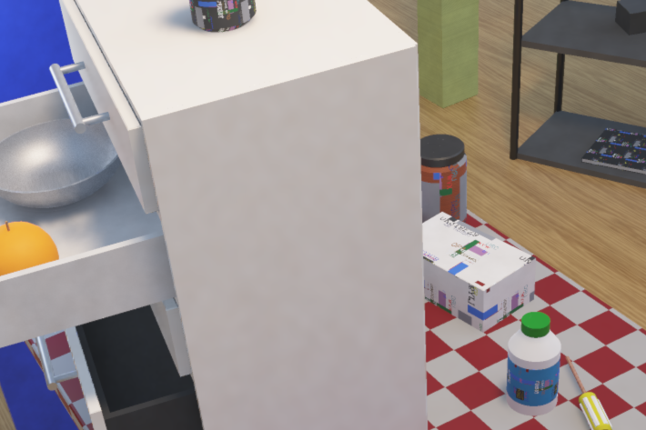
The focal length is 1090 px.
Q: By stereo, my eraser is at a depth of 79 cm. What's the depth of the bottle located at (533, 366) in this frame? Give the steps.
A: Actual span: about 5.4 cm
Endpoints: (508, 362), (559, 364)
Apparent span = sqrt((559 - 508)^2 + (364 - 362)^2) = 51 px
Distance = focal length * actual span / apparent span = 1090 * 5.4 / 51 = 115.4 cm
